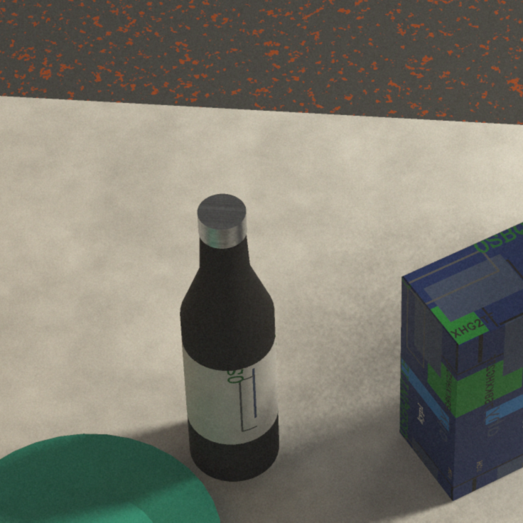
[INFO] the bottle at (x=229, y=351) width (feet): 0.2
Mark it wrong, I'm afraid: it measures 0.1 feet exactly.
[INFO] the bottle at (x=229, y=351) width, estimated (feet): 0.1
